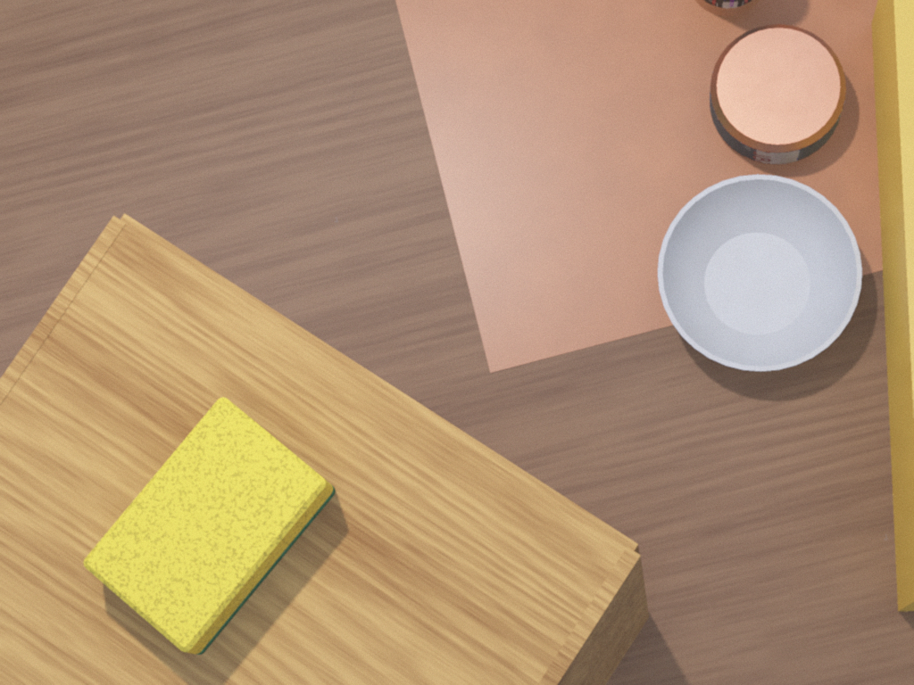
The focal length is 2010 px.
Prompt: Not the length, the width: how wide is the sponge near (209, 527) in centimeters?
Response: 6.4

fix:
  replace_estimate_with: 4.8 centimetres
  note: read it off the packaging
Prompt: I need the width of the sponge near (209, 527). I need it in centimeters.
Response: 4.8

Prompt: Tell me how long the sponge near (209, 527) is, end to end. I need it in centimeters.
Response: 6.9

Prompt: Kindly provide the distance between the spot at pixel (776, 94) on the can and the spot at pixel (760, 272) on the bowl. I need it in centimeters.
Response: 8.5

